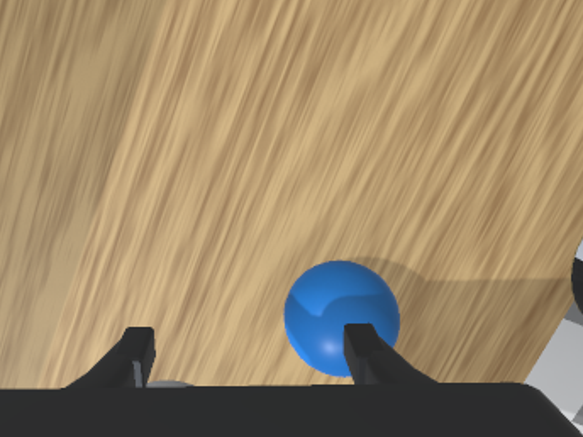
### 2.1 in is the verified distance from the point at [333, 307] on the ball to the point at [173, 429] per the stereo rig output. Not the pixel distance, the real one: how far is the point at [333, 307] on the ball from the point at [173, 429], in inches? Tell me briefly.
2.1 in

